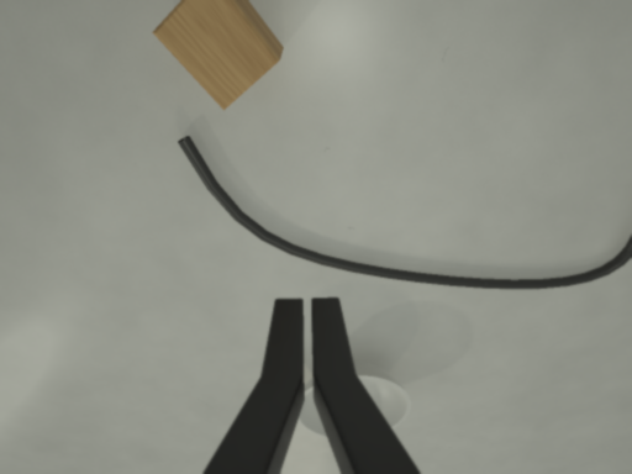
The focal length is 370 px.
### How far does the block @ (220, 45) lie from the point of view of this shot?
The depth is 13.4 centimetres.

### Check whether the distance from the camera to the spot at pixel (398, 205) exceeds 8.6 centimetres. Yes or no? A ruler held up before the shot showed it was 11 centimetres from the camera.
Yes.

